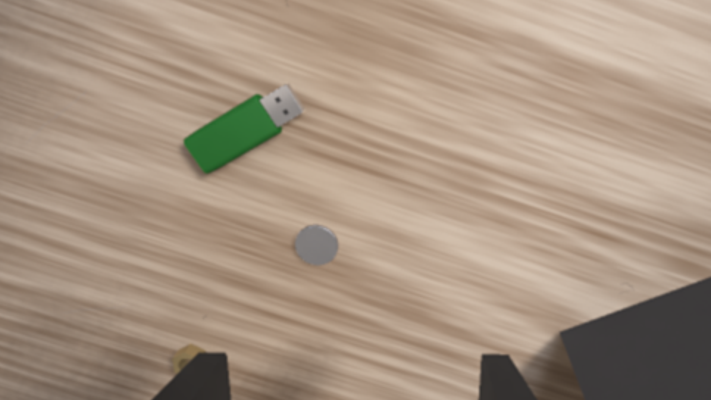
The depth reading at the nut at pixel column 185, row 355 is 24.7 cm.
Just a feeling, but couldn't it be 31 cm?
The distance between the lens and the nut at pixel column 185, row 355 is 24.7 cm.
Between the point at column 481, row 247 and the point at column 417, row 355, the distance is 6 cm.
